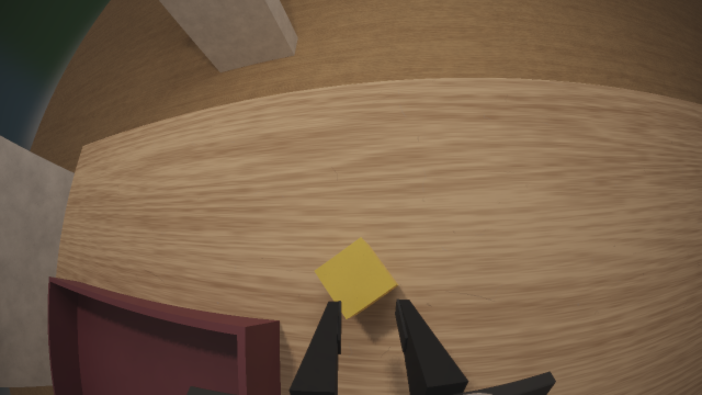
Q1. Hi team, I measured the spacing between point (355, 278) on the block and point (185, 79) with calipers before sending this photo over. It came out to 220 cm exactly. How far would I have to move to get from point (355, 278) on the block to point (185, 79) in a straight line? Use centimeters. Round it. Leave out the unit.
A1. 220

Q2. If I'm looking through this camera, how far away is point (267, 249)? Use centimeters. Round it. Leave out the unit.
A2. 25

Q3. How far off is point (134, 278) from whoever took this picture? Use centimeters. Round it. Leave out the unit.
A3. 28

